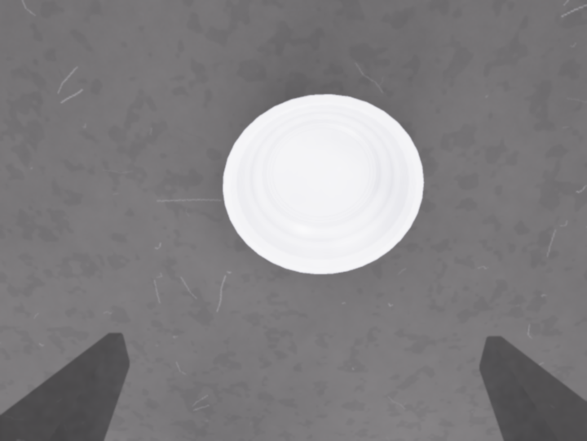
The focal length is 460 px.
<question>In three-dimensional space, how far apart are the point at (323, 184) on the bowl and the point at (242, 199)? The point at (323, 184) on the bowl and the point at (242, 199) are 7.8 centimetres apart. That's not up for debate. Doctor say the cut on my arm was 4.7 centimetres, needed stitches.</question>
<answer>7.8 centimetres</answer>
